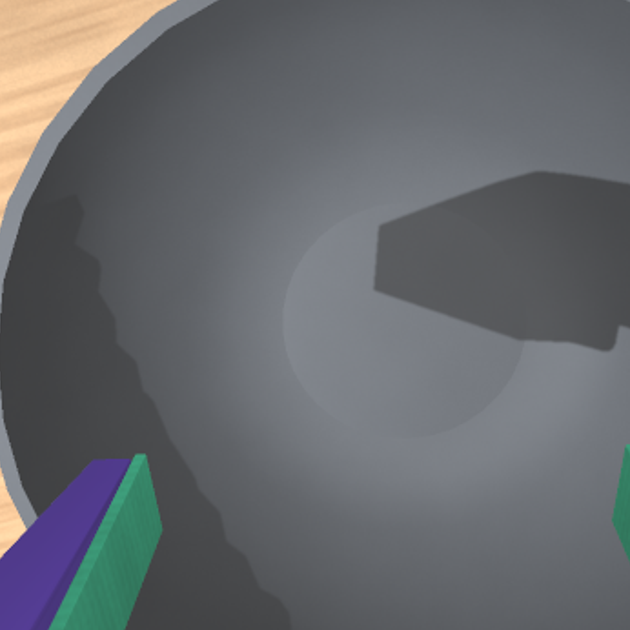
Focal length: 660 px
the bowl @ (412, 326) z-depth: 170 millimeters
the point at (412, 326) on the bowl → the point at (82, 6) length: 111 millimeters
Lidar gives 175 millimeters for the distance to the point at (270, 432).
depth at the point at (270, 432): 175 millimeters
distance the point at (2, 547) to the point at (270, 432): 87 millimeters
